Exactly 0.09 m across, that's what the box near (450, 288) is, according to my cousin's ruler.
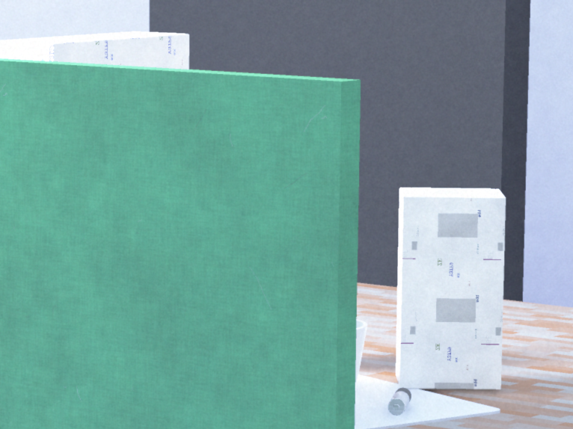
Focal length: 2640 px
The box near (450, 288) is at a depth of 2.27 m.
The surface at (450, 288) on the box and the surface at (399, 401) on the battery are 0.15 m apart.
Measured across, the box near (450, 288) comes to 0.09 m.
